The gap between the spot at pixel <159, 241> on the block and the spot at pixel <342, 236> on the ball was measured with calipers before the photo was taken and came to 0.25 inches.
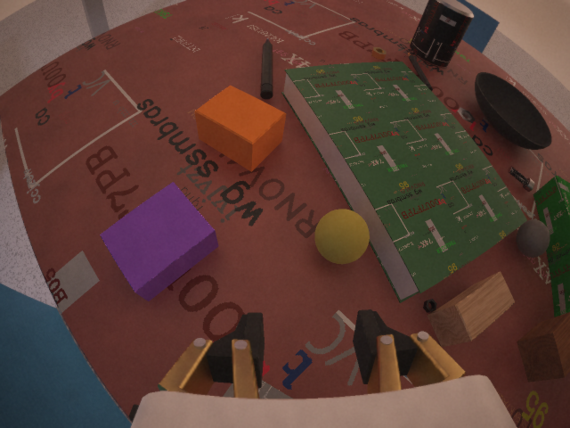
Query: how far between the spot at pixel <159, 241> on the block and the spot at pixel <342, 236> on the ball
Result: It looks closer to 4.7 inches, so I'd double-check that 0.25 inches.
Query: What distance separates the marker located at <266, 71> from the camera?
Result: ~11.9 inches
